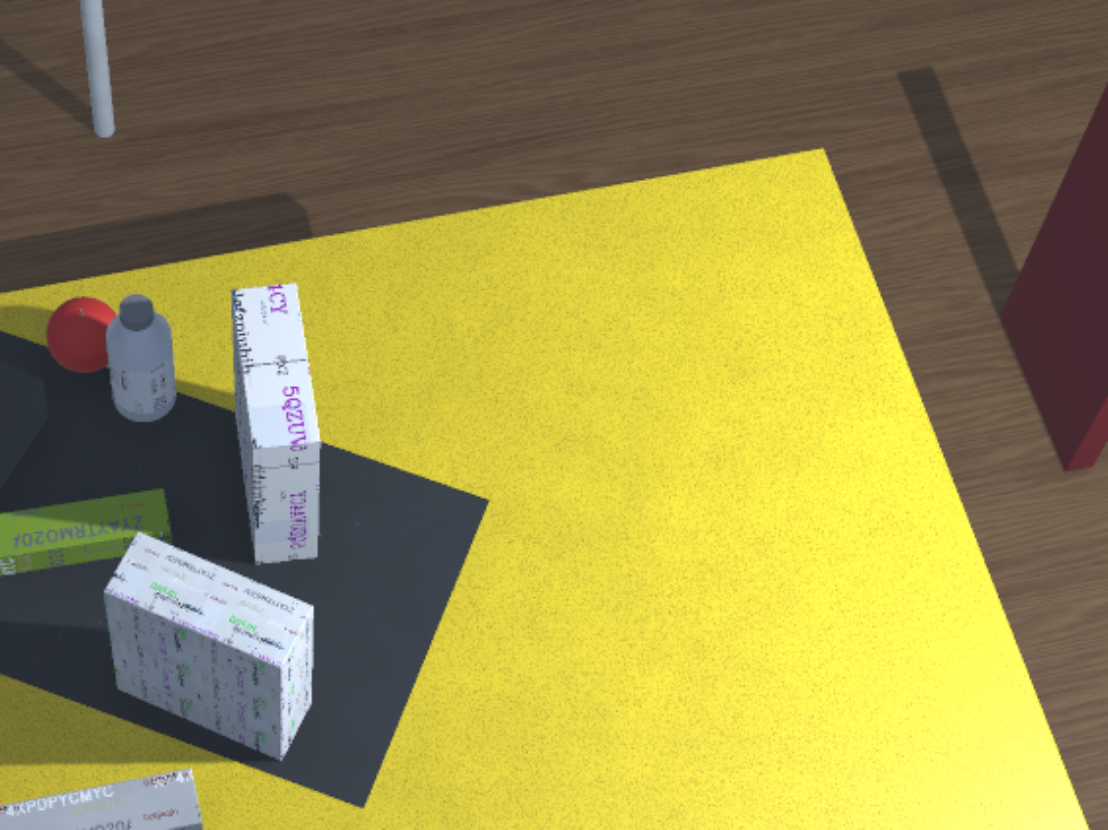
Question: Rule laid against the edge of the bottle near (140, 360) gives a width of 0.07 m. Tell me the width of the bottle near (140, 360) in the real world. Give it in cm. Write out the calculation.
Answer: Actual span ≈ 7.0 cm (from the question)
Answer: 7.0 cm
